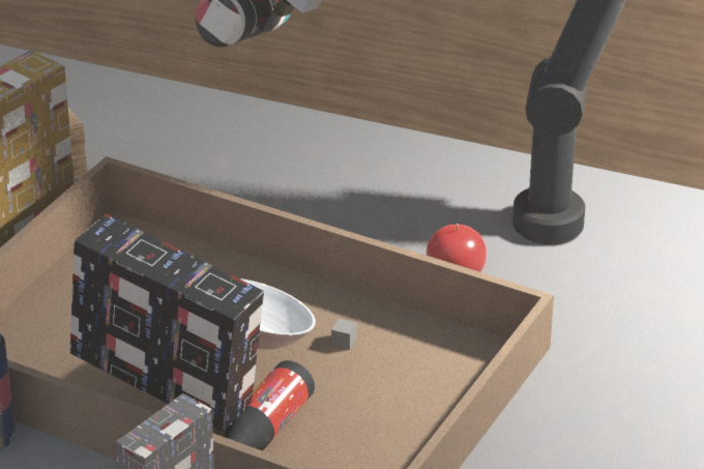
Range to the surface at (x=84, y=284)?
7.7 ft.
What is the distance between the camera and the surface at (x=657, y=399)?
8.2 ft.
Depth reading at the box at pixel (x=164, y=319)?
7.6 ft.
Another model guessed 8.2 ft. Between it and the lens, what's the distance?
7.6 ft.
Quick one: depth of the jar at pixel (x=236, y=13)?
8.5 ft.
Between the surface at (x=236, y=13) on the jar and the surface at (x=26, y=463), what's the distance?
1.9 ft.
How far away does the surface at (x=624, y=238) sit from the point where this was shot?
9 ft.
